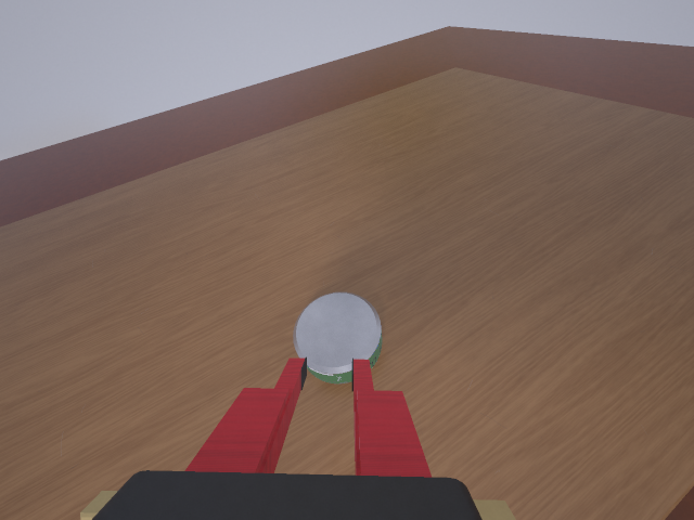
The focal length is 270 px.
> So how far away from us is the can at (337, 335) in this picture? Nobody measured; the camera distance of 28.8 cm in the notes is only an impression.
Depth: 24.9 cm.
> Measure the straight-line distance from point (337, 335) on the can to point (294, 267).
roughly 14.2 cm
